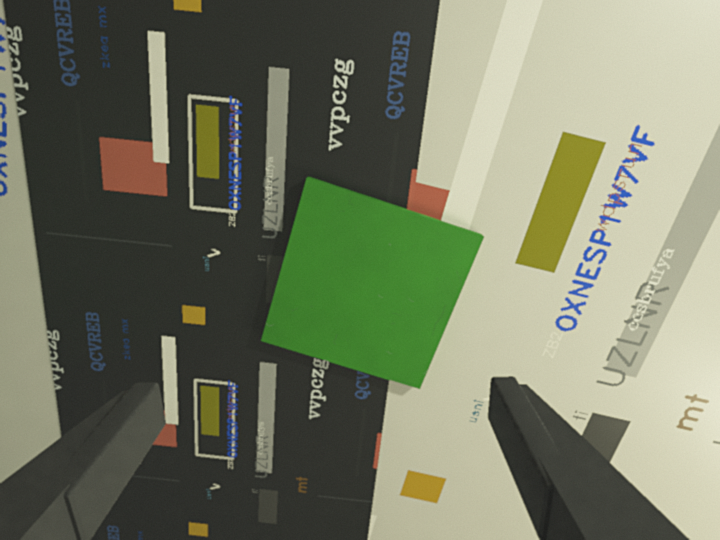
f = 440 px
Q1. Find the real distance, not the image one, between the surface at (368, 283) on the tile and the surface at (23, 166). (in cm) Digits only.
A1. 20

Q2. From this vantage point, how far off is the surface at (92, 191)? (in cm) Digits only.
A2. 24.1

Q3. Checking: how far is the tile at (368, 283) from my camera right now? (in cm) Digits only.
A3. 24.4

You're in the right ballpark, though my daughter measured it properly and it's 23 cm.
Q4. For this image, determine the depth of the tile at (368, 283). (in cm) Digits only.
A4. 23

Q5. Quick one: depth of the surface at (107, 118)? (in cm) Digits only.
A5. 21.6

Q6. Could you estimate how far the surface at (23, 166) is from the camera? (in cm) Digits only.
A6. 22.6

